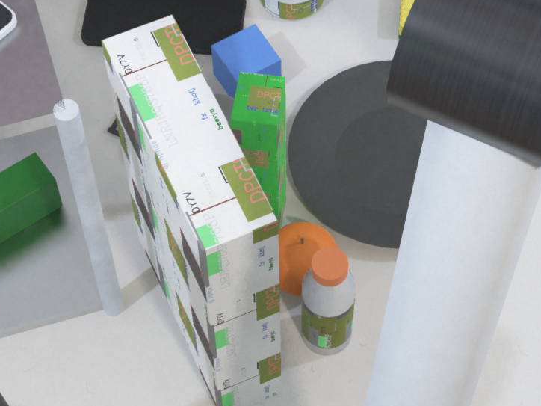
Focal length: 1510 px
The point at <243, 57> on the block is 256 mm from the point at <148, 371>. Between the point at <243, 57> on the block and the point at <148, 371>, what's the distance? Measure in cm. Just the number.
25.6

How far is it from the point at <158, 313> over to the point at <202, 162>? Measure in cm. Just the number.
26

